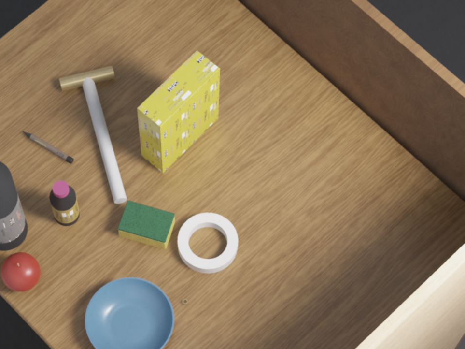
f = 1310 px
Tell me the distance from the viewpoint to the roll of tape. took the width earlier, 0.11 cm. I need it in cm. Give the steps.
0.11 cm can't be right, so I'll go by the picture.
Physical size ≈ 11.4 cm
Edge pixels: (177, 242), (237, 242)
Apparent size = 237 - 177 = 60 px
Distance = focal length * physical size / apparent size = 1310 * 11.4 / 60 = 248.9 cm
